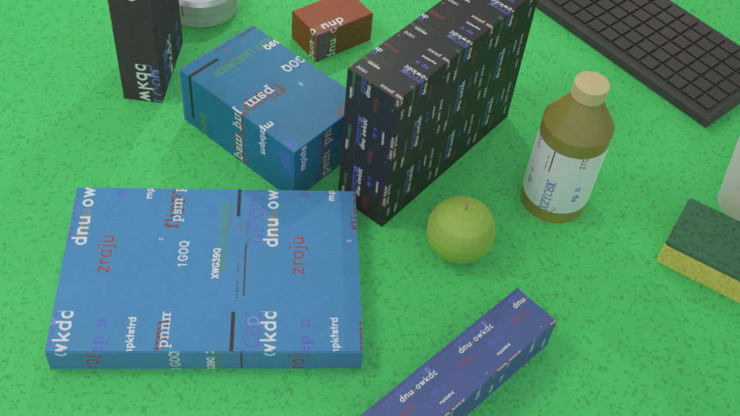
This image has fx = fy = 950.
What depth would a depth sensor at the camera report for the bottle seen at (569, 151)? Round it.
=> 83 cm
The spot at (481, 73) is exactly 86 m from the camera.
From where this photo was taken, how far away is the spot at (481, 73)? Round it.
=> It looks closer to 86 cm, so I'd double-check that 86 m.
